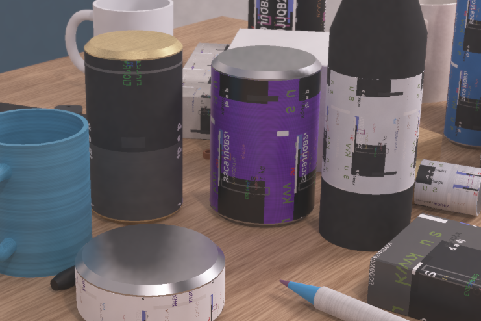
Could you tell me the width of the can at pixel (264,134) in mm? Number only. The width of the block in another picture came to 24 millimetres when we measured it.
72
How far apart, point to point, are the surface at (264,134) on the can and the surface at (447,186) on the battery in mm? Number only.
138
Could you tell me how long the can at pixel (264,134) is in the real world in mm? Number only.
126
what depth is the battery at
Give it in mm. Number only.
673
